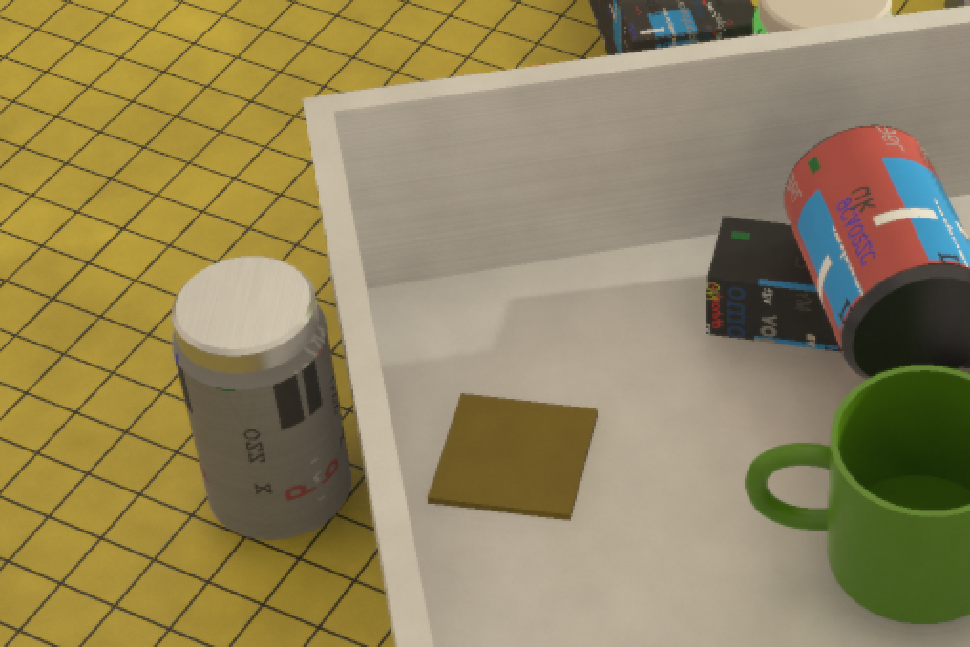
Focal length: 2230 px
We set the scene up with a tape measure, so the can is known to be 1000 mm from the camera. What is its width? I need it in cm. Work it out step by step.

Depth = 100.0 cm (as stated)
Edges: (816, 284), (958, 225)
Size in the image = √((958 - 816)² + (284 - 225)²) = 154 px
Physical size = depth · size in the image / focal length = 100.0 · 154 / 2230 = 6.9 cm
